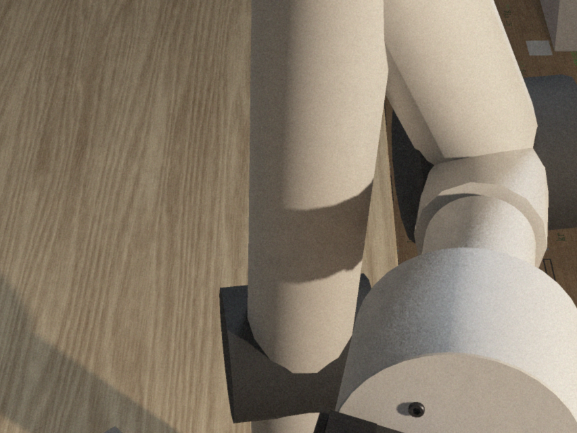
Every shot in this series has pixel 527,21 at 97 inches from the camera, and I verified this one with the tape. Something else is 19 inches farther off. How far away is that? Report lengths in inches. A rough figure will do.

116 inches

